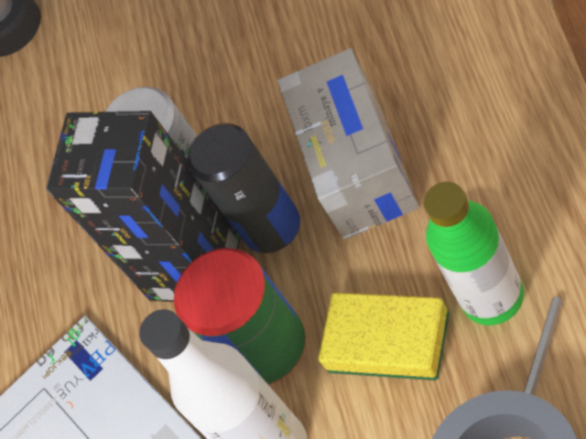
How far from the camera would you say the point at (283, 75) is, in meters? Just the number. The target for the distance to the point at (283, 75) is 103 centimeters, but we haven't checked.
1.43
